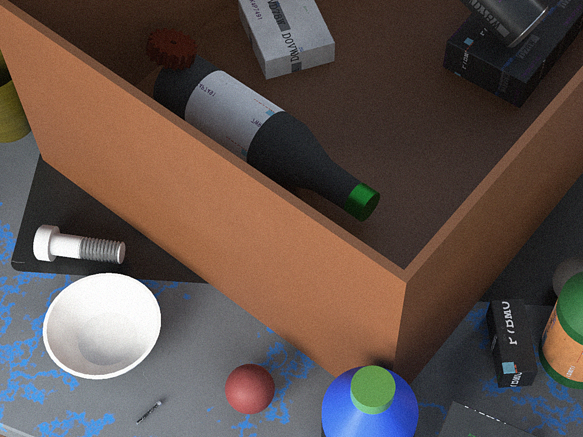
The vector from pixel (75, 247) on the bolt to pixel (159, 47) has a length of 0.193 m.
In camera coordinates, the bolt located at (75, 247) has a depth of 0.885 m.
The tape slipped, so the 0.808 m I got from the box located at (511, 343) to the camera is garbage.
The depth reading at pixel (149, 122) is 0.734 m.
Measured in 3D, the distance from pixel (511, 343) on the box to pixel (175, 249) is 0.295 m.
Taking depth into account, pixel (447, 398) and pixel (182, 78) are 0.371 m apart.
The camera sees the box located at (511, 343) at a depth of 0.822 m.
